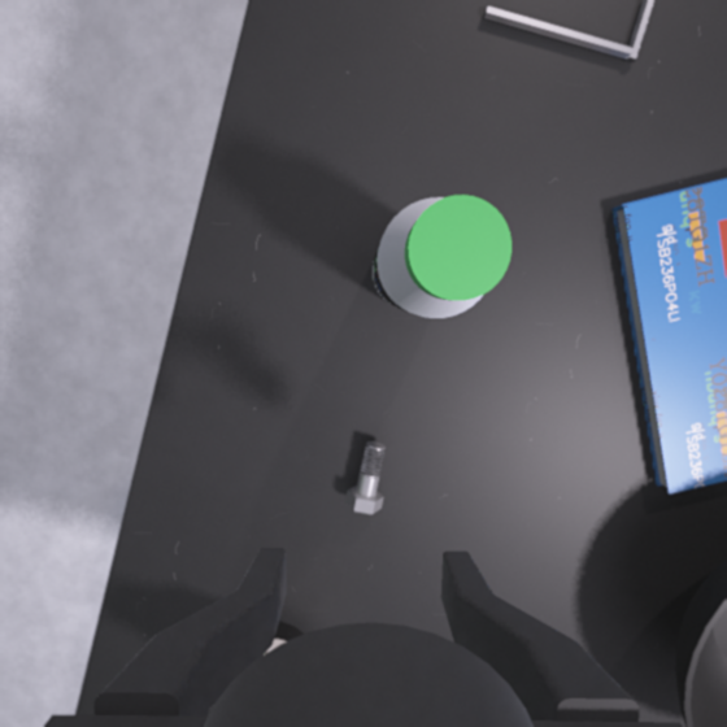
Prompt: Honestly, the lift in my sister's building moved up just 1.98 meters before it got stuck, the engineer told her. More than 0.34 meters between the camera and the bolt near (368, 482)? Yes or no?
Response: no

